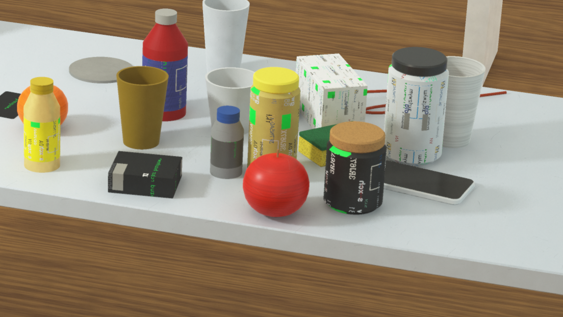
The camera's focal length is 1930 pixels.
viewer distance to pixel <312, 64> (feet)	8.9
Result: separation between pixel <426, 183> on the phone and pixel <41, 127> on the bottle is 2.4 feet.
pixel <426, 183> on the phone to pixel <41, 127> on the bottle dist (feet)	2.4
